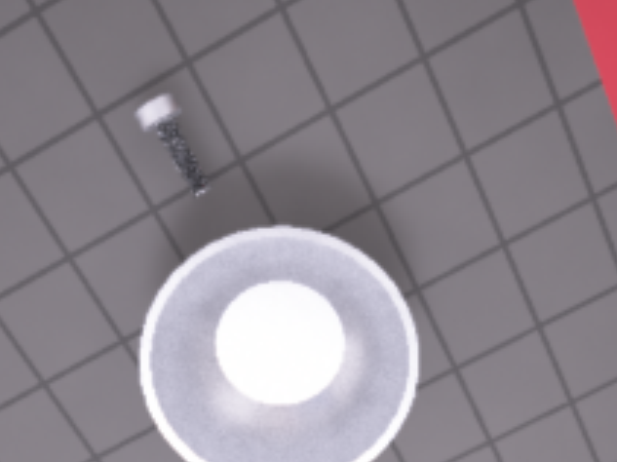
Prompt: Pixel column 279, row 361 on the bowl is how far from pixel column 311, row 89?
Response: 10.1 cm

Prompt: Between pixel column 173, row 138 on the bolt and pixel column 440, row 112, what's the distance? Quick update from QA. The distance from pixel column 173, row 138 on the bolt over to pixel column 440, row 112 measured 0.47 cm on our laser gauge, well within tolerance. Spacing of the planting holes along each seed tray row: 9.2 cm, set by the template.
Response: It looks closer to 9.6 cm, so I'd double-check that 0.47 cm.

